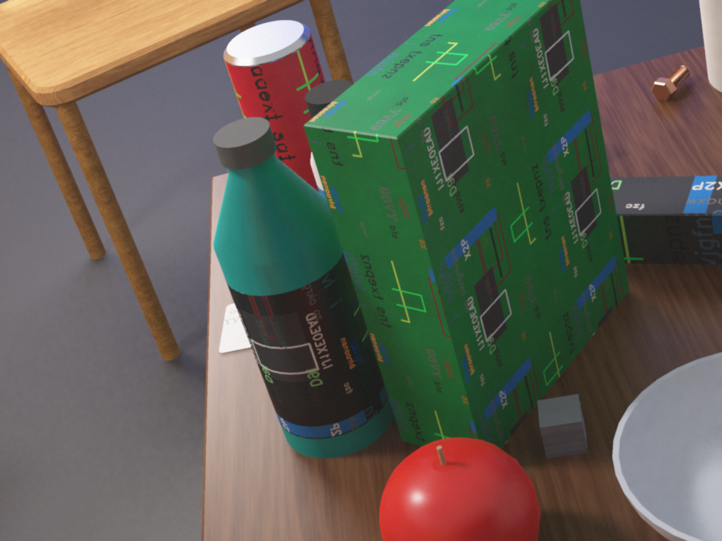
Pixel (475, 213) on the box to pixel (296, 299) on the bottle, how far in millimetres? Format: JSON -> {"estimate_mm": 105}
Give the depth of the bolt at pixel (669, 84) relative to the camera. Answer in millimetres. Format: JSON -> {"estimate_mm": 969}
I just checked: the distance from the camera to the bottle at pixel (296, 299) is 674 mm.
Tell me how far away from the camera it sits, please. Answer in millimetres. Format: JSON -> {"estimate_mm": 674}
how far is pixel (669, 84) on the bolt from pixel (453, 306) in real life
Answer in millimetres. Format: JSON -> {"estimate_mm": 394}
